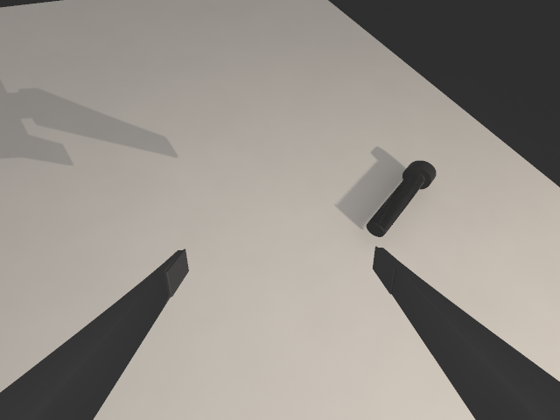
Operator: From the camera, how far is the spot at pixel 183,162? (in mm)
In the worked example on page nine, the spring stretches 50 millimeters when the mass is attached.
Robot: 273 millimeters
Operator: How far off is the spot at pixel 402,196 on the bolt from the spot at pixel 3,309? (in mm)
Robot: 367 millimeters
